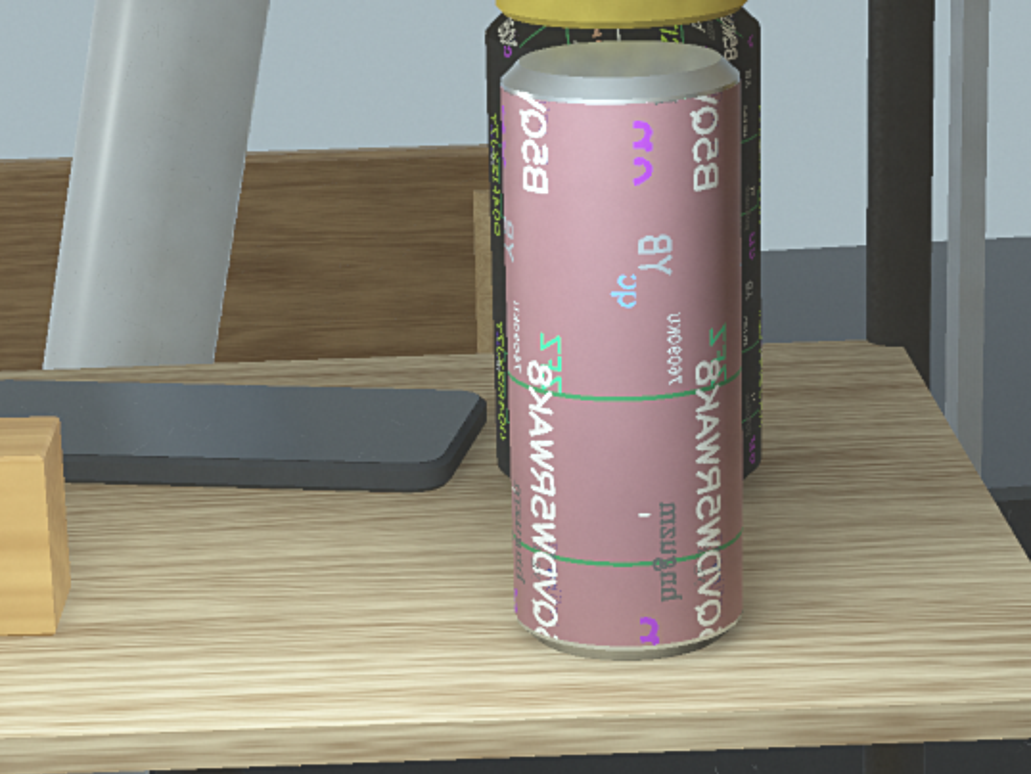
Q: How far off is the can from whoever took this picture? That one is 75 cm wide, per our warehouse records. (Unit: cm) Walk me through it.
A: 75 cm can't be right, so I'll go by the picture.
Real size: about 5.2 cm
Endpoints: (509, 353), (741, 347)
Size in pixels = sqrt((741 - 509)^2 + (353 - 347)^2) = 232 px
Focal length: about 3320 px
Depth = focal length * real size / size in pixels = 3320 * 5.2 / 232 = 74.4 cm
